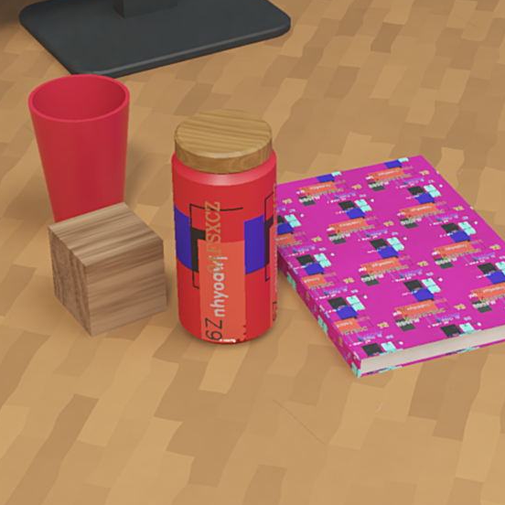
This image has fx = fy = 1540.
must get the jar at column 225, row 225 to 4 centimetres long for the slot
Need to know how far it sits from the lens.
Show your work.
Physical span ≈ 15.5 cm
Opposite edges: (222, 109), (228, 344)
Span in pixels = √((228 - 222)² + (344 - 109)²) = 235 px
Depth = focal length · physical span / span in pixels = 1540 · 15.5 / 235 = 101.6 cm
